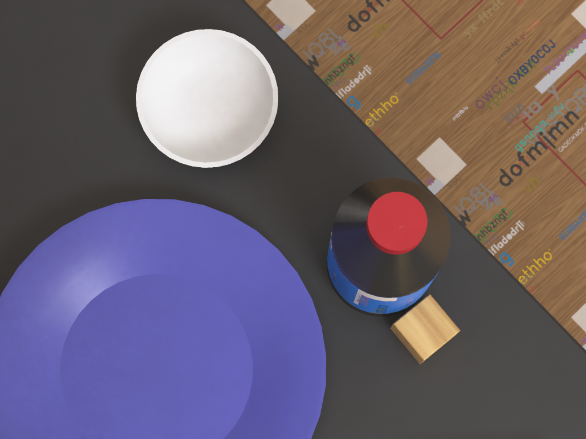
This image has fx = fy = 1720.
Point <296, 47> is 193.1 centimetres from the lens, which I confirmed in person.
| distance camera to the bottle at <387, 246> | 86.1 centimetres |
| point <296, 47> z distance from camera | 193.1 centimetres |
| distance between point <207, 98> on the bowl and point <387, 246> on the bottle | 20.9 centimetres |
